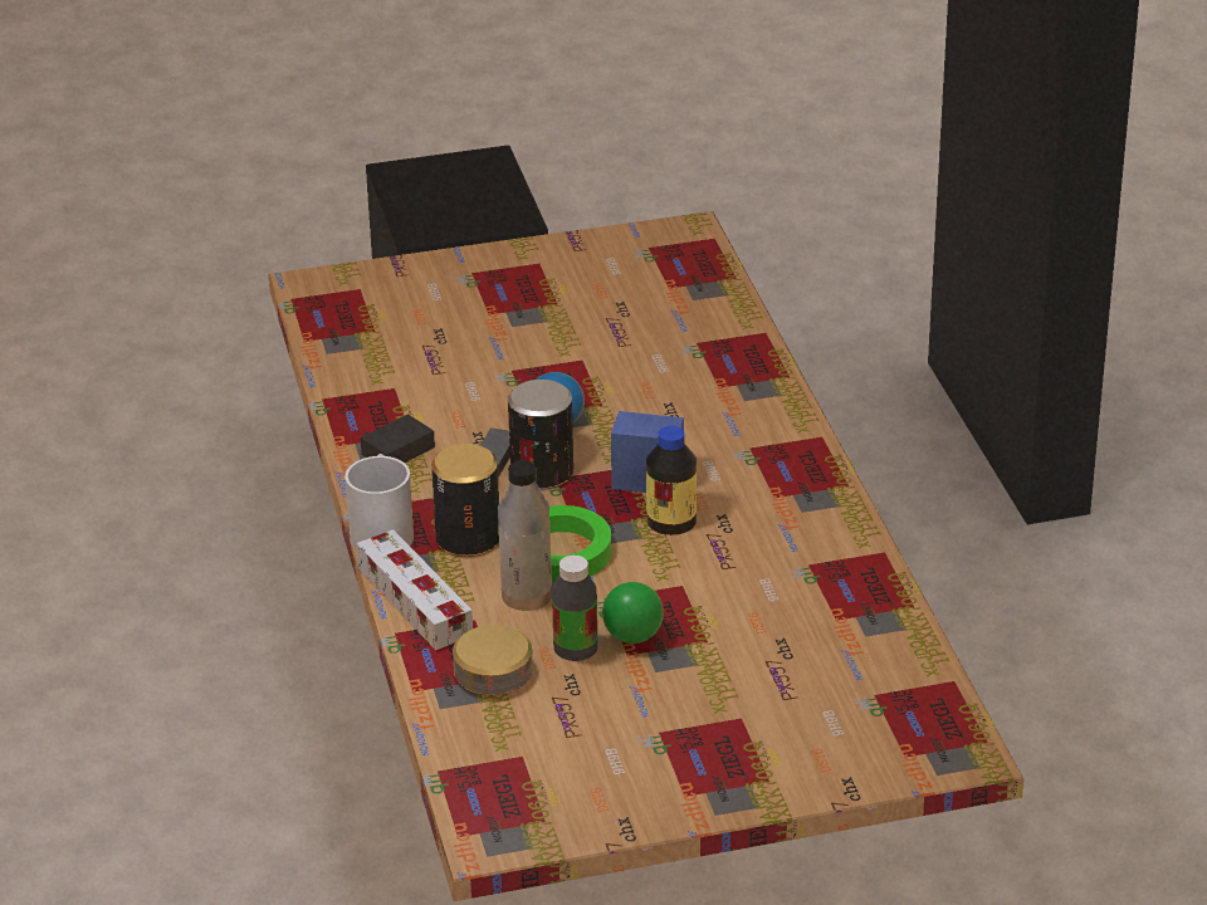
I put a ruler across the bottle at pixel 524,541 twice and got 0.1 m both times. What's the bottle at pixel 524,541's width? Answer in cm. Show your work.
Physical size ≈ 10.0 cm (as stated)
There's nothing to calculate: the width is 10.0 cm.
